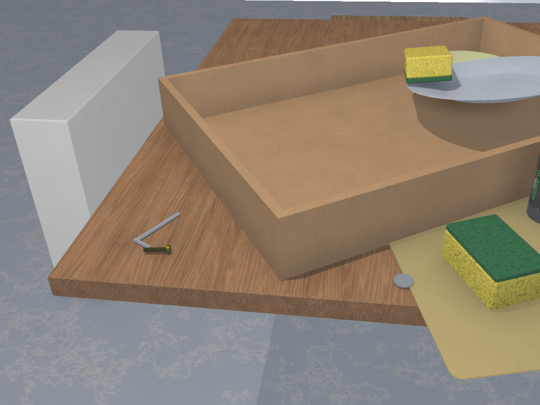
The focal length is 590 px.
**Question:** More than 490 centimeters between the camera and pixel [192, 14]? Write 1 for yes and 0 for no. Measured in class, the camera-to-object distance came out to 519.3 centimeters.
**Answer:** 1.

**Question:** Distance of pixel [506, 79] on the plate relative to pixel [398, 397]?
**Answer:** 112 centimeters.

